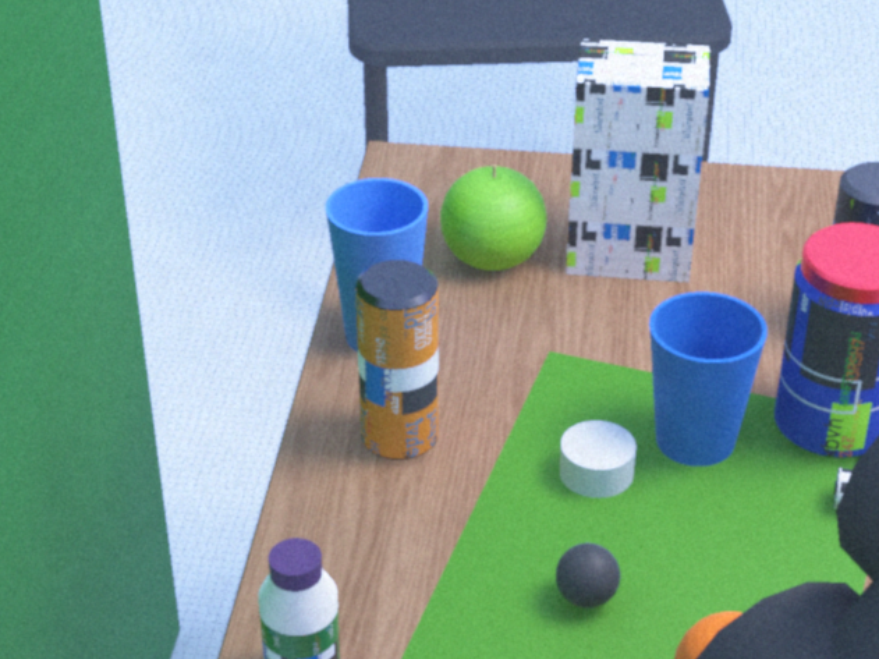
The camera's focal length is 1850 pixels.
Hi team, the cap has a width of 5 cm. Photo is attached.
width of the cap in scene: 5 cm
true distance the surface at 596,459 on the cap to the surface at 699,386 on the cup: 9 cm
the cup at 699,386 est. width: 7 cm
